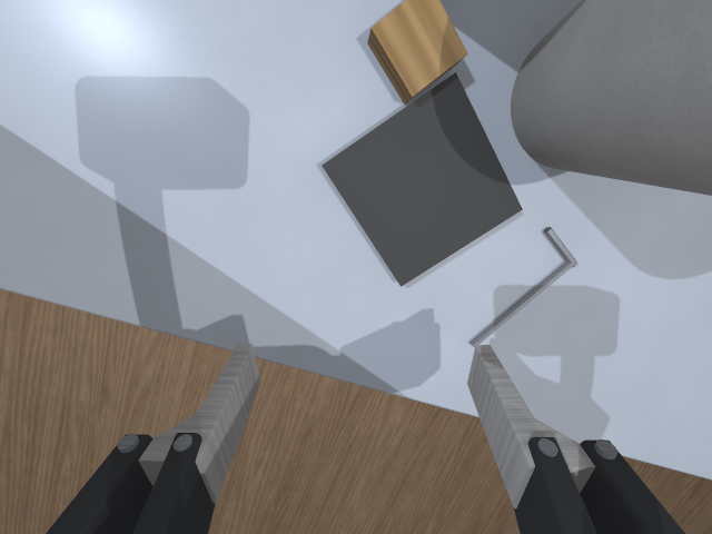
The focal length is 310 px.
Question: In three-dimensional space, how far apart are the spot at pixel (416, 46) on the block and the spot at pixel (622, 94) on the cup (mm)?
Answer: Approx. 68 millimetres.

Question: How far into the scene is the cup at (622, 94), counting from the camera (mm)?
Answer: Approx. 74 millimetres.

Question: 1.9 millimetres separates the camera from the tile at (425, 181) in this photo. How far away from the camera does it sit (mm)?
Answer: It looks closer to 131 millimetres, so I'd double-check that 1.9 millimetres.

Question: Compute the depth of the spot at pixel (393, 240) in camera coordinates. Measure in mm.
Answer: Approx. 137 millimetres.

